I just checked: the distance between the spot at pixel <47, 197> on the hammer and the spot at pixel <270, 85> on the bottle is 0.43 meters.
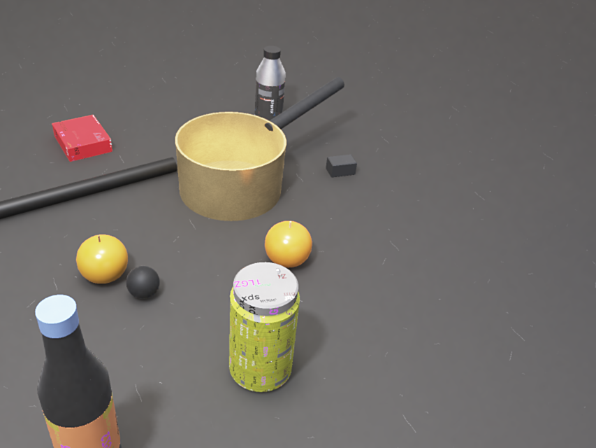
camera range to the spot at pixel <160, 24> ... 1.51 meters
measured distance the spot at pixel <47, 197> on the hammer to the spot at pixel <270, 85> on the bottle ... 0.43 meters
